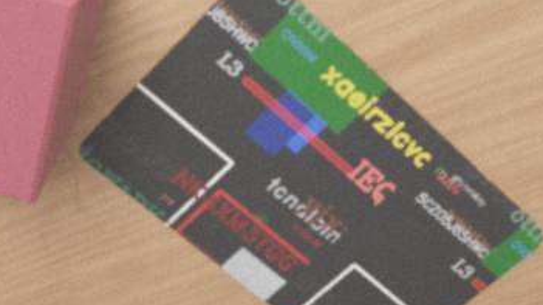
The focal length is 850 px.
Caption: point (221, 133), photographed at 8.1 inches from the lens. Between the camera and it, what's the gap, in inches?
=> 8.1 inches
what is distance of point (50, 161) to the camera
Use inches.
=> 6.9 inches
